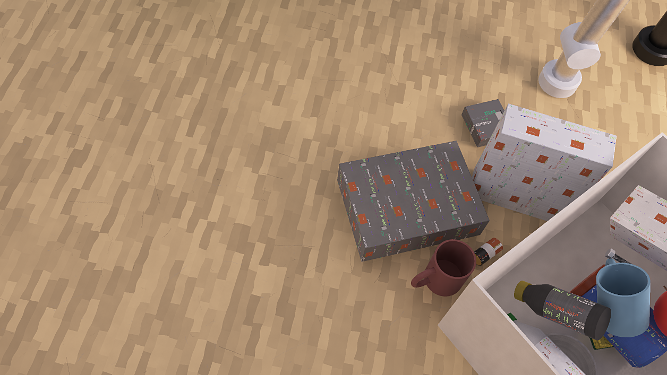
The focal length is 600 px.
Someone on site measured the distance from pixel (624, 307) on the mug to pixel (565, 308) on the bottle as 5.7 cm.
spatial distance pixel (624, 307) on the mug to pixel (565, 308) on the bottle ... 5.7 cm
